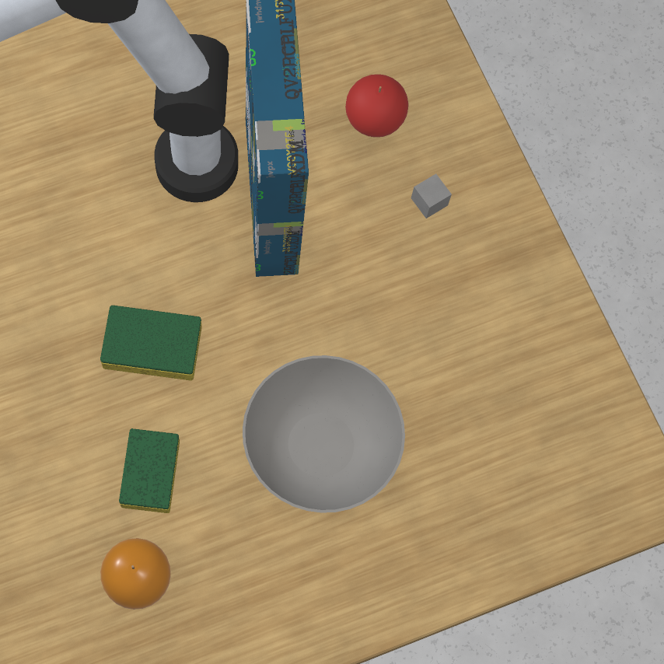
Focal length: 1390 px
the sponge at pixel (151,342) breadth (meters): 0.07
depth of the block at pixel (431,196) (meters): 1.65
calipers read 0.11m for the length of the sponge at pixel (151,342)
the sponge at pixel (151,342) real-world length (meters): 0.11
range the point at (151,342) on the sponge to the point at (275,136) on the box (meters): 0.32
